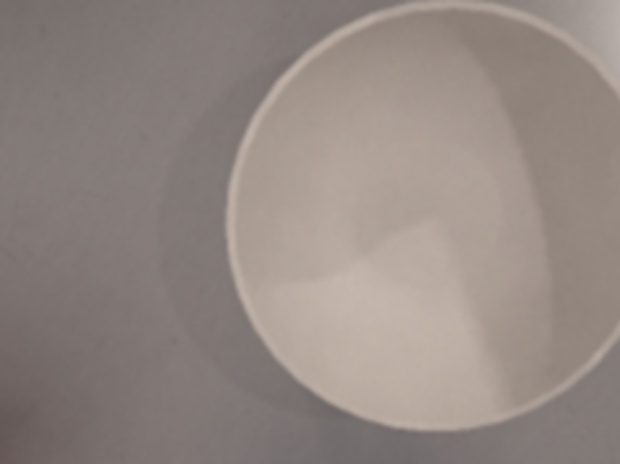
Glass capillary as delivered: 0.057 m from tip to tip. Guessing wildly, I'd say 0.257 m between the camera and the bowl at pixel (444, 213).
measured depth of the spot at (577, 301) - 0.302 m.
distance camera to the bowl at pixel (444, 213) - 0.324 m.
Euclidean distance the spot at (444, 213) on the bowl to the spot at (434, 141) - 0.031 m.
